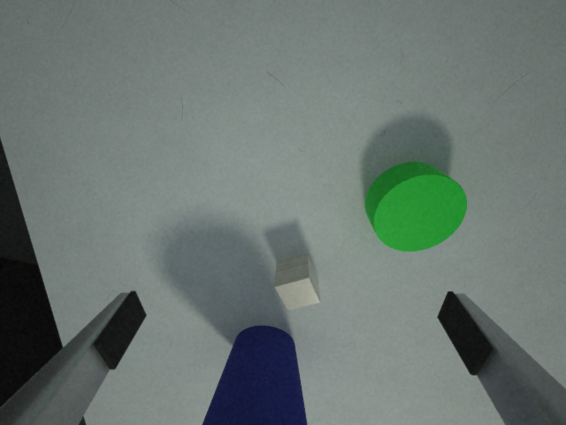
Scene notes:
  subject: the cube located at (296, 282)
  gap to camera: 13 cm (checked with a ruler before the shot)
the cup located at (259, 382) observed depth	13.9 cm
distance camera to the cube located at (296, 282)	13 cm
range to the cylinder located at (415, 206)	11 cm
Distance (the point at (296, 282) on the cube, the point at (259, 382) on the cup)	6.1 cm
